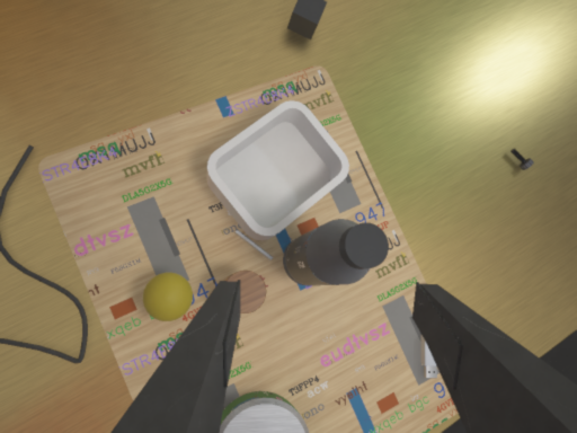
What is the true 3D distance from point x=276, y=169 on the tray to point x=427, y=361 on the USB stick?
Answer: 24.5cm
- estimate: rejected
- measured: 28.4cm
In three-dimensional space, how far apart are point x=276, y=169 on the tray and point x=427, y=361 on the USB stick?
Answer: 28.4cm
